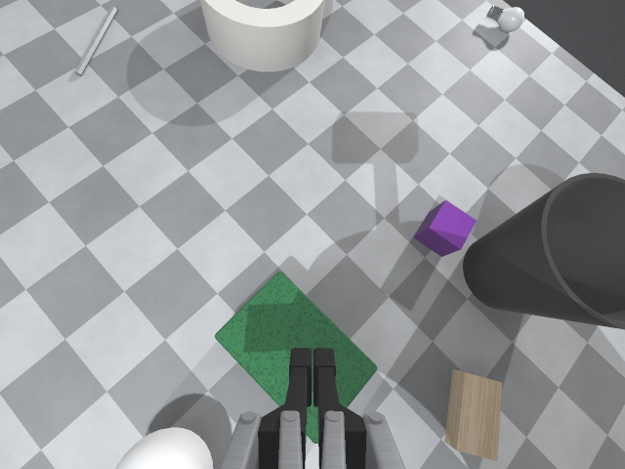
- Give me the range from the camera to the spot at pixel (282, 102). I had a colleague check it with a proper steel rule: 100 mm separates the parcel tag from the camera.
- 292 mm
